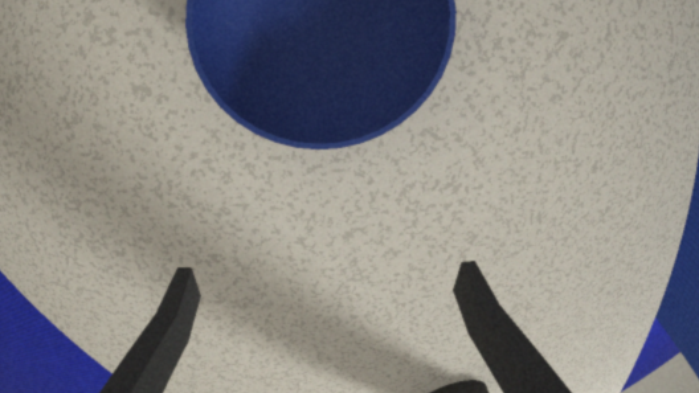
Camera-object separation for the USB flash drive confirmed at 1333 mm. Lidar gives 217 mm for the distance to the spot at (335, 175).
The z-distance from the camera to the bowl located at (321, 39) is 171 mm.
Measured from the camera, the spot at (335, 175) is 217 mm away.
